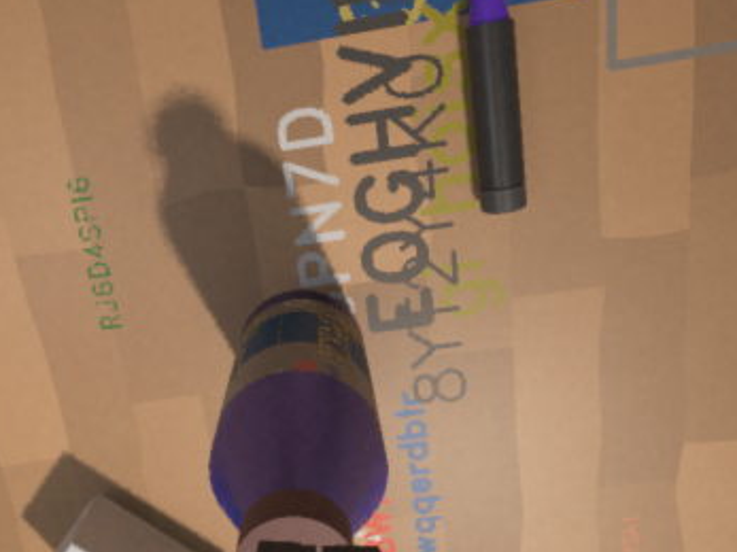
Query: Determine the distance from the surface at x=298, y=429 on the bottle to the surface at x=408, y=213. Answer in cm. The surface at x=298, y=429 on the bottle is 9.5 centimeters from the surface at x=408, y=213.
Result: 9.5
